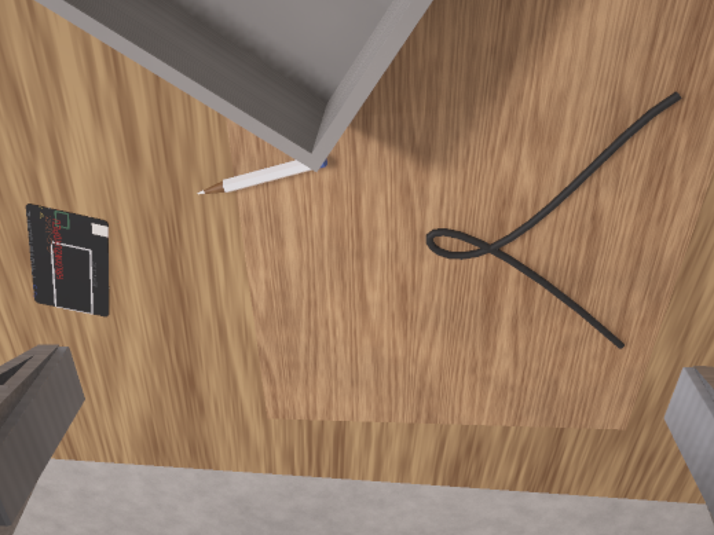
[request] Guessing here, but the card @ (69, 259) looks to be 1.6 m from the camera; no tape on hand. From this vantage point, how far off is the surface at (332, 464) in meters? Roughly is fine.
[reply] ~0.56 m
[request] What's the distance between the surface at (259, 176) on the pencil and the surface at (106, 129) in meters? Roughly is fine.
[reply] ~0.1 m
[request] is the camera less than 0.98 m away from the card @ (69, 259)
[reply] Yes
